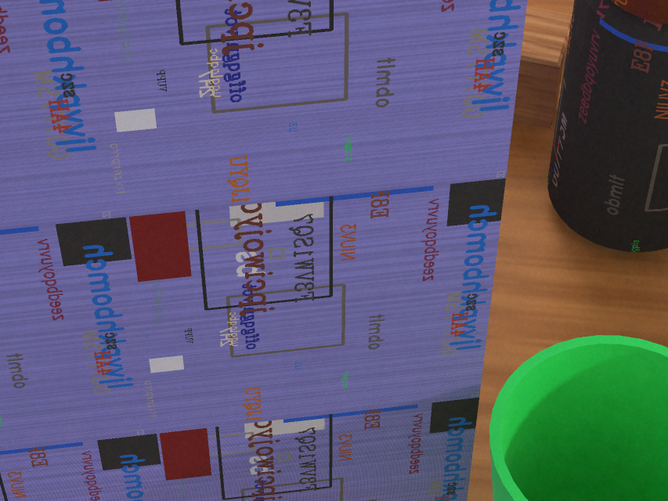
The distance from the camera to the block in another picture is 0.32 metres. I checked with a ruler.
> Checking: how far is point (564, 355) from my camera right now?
About 0.493 metres from the camera.
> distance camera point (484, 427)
Roughly 0.597 metres.
